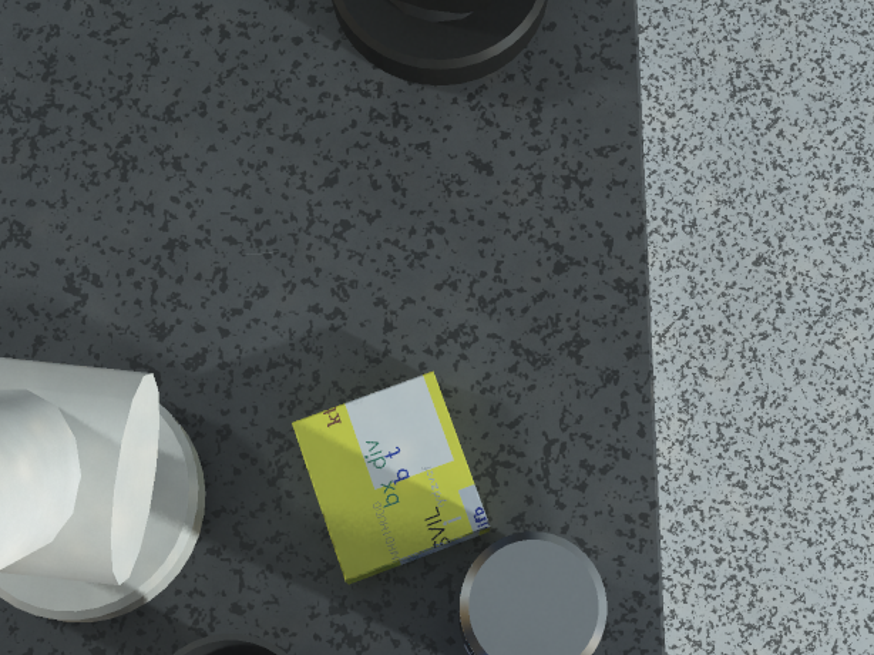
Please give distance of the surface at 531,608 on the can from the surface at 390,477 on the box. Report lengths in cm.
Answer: 13.5
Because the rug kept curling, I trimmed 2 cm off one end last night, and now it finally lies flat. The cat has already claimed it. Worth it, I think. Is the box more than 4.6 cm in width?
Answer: Yes.
